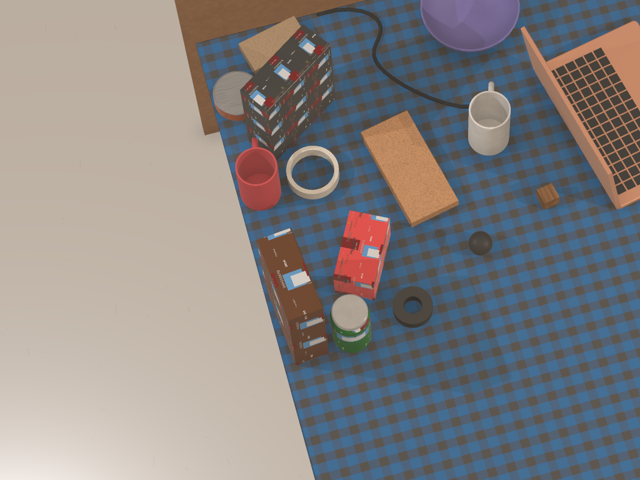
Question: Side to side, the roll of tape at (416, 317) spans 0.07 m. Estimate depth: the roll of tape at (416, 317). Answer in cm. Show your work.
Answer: Real size = 7.0 cm (as stated)
Opposite edges: (392, 307), (432, 307)
Apparent size = 432 − 392 = 40 px
Focal length ≈ 2360 px
Distance = focal length × real size / apparent size = 2360 × 7.0 / 40 = 413.0 cm
